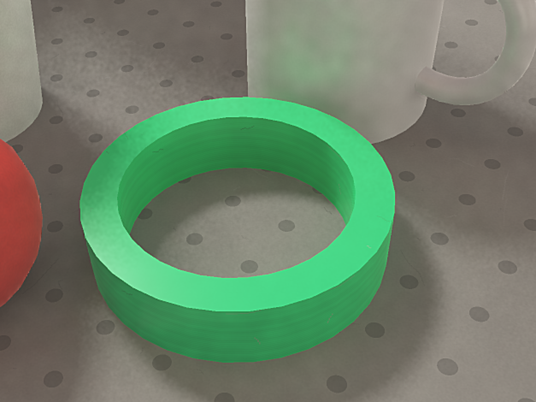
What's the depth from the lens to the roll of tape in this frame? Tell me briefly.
Maybe 202 mm.
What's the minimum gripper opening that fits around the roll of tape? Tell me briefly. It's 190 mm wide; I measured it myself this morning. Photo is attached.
190 mm
